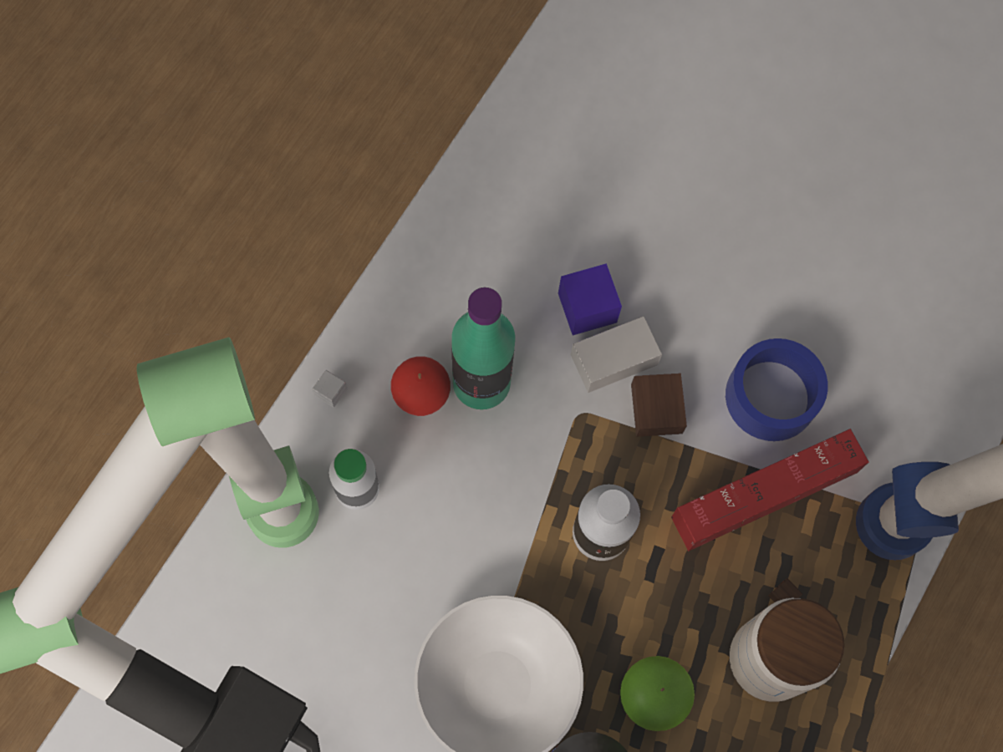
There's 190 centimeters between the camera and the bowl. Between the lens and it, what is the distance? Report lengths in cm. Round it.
190 centimeters
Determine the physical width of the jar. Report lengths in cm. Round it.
roughly 11 centimeters
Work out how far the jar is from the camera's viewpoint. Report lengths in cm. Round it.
roughly 174 centimeters
